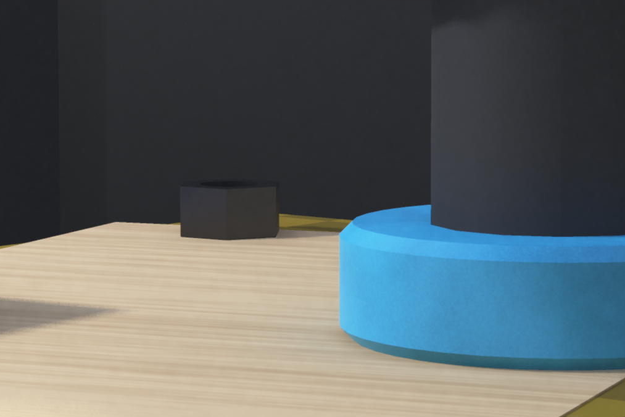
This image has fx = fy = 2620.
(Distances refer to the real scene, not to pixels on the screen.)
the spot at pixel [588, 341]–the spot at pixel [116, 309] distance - 187 mm
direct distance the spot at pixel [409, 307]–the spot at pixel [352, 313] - 30 mm
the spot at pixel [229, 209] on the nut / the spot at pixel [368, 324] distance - 282 mm
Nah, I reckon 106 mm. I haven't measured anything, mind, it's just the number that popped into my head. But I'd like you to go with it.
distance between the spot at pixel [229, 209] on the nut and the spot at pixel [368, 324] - 282 mm
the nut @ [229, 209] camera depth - 1039 mm
